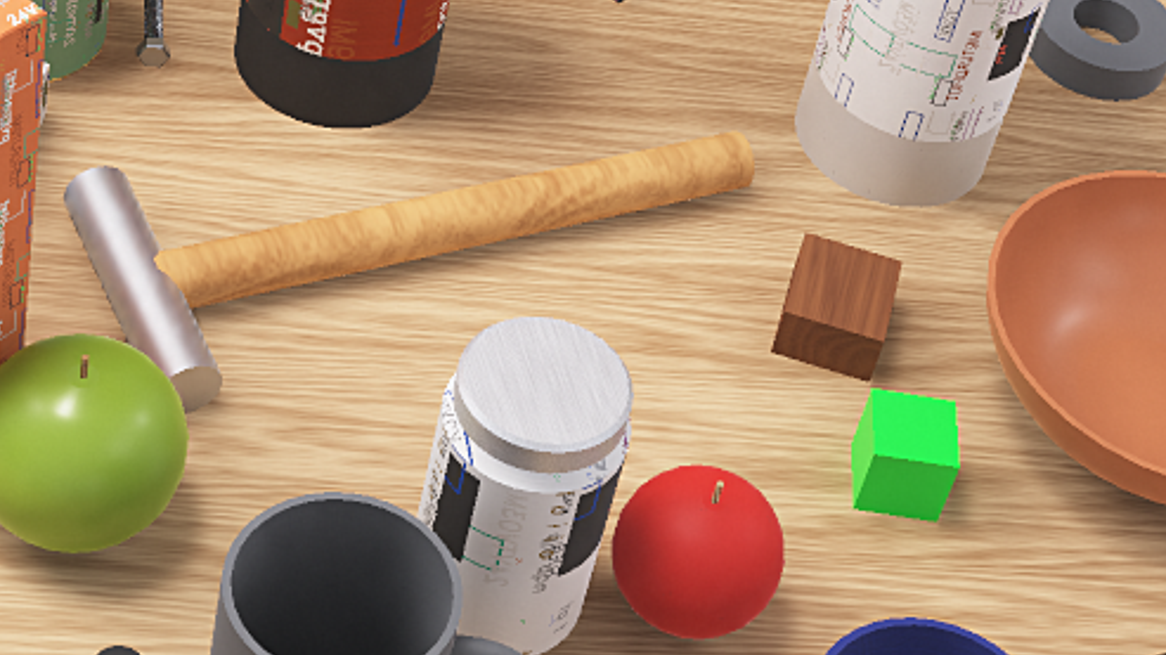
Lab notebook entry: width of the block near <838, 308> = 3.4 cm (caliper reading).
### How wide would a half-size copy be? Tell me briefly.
Going by the figure you gave, it's 1.7 cm.

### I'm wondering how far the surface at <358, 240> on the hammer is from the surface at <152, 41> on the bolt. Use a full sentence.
The surface at <152, 41> on the bolt and the surface at <358, 240> on the hammer are 11.8 cm apart.

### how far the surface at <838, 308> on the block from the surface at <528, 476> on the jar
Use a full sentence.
Between the surface at <838, 308> on the block and the surface at <528, 476> on the jar, the distance is 19.1 cm.

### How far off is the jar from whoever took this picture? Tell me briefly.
The camera is separated from the jar by 77.6 cm.

